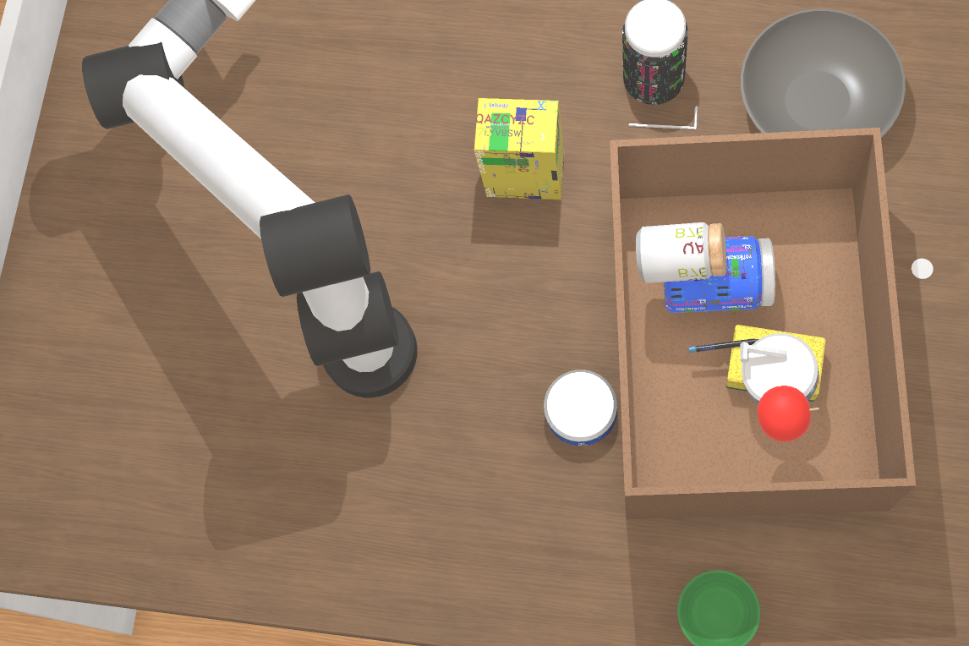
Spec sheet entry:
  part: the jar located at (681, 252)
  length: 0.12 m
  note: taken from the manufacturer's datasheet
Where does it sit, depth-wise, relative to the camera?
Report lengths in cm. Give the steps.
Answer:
True span = 12.0 cm (your figure)
Edges: (636, 255), (725, 249)
Span in the image = √((725 − 636)² + (255 − 249)²) = 89 px
Focal length ≈ 1490 px
Distance = focal length × true span / span in the image = 1490 × 12.0 / 89 = 200.9 cm
